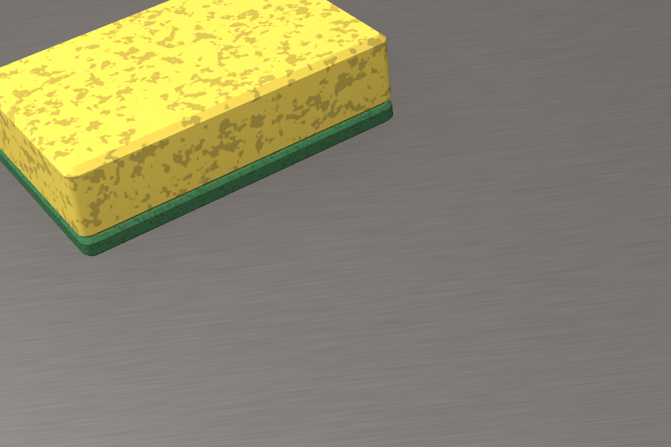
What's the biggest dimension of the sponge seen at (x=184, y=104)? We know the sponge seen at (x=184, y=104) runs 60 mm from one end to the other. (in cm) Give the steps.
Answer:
Physical span = 6.0 cm, as given
There's nothing to calculate: the length is 6.0 cm.
